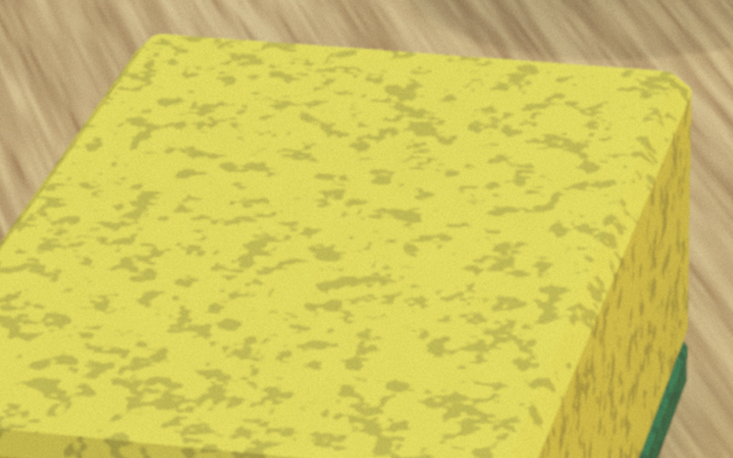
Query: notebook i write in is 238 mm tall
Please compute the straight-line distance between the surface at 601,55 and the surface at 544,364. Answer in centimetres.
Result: 17.8
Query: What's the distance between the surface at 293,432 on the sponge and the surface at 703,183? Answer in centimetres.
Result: 15.7
